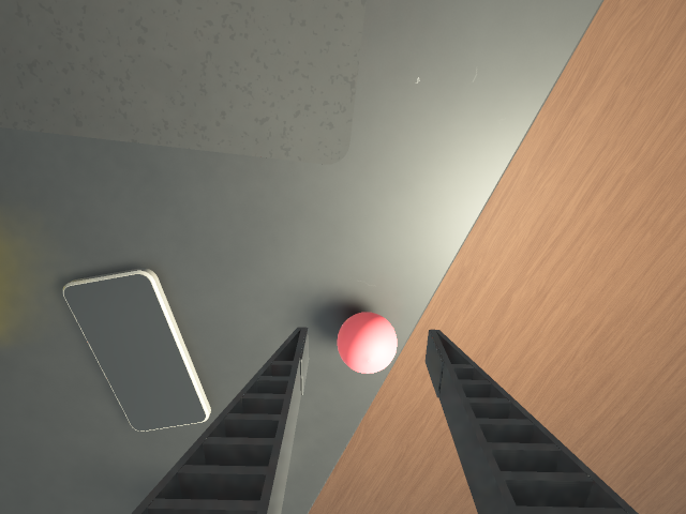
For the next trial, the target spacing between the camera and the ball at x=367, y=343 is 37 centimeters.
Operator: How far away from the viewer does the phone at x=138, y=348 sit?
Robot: 26.1 centimeters.
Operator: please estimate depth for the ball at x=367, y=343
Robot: 22.6 centimeters.
